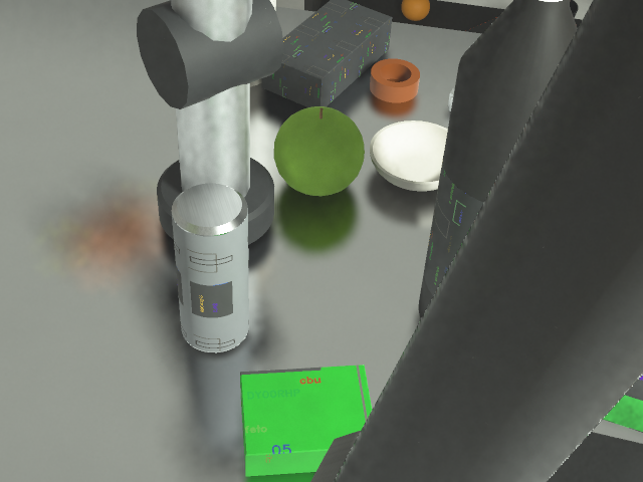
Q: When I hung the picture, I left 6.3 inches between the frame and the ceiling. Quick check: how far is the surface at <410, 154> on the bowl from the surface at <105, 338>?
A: around 13.4 inches
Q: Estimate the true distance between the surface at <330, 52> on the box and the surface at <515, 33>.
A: around 15.9 inches
